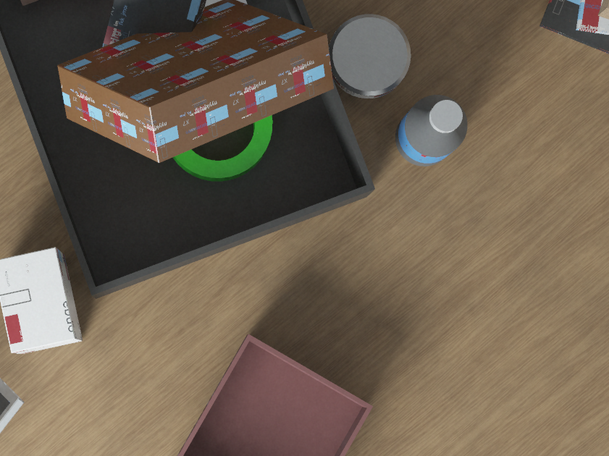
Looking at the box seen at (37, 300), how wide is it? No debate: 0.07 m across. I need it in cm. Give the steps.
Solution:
True size: about 7.0 cm (from the question)
No estimate is needed, so the answer is 7.0 cm.
